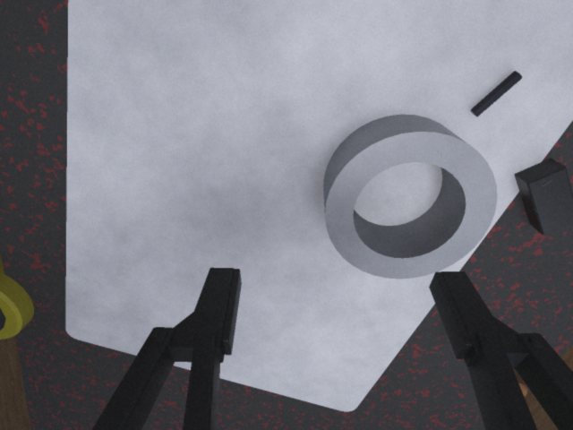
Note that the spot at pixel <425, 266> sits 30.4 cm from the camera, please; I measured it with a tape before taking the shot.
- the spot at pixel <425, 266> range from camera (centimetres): 30.4
